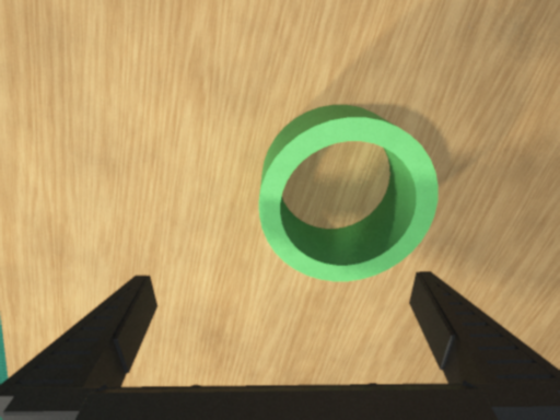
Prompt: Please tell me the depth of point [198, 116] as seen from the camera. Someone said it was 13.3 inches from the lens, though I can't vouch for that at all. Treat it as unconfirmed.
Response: Point [198, 116] has a depth from the camera of 8.4 inches.

